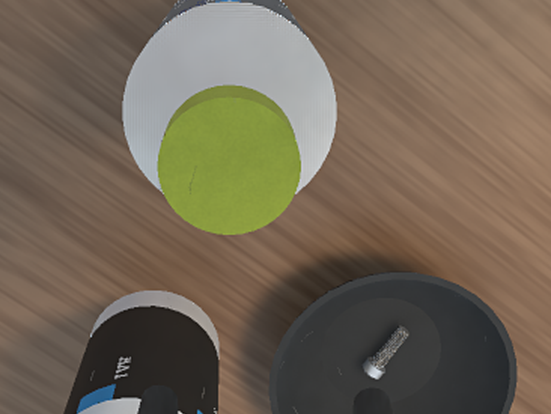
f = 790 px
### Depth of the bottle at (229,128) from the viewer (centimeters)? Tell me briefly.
16.2 cm.

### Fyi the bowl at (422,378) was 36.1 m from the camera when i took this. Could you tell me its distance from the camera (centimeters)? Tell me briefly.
36.1 m can't be right. It looks like about 36.1 cm.

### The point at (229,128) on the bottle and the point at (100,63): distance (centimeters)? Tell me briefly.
Around 16.5 cm.

